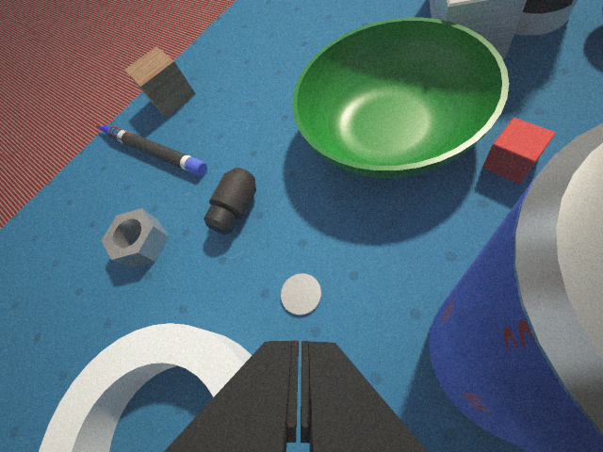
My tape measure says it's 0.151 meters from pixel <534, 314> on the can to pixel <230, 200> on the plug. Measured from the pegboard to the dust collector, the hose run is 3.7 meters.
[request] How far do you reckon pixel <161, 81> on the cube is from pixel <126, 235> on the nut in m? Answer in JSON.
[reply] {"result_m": 0.113}
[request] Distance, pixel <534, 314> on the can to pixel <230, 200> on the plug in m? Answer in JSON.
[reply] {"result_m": 0.151}
